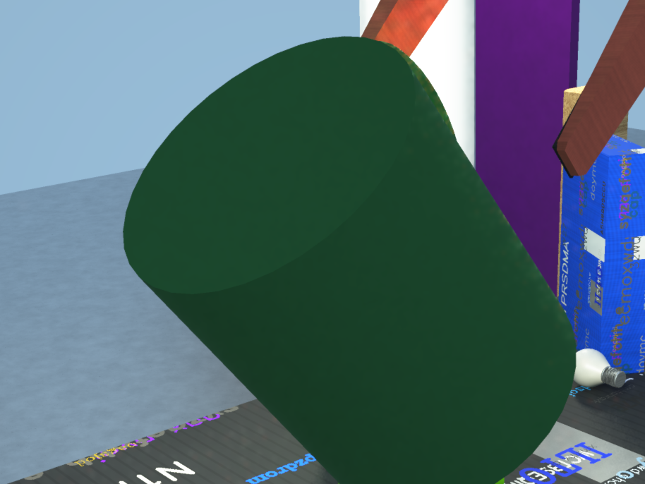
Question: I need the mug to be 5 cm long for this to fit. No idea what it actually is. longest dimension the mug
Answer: about 11.2 cm

